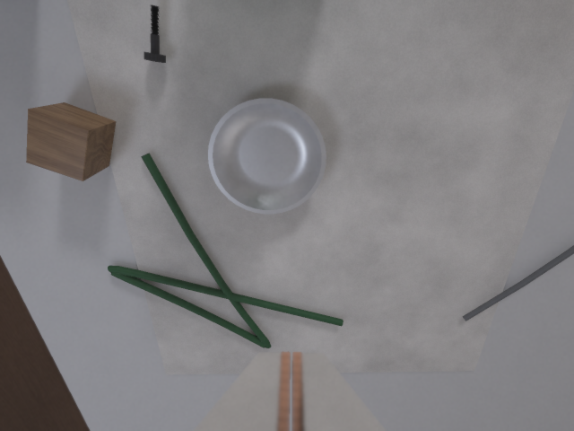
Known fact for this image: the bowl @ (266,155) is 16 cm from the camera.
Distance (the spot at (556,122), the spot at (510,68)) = 3.9 cm
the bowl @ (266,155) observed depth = 16 cm
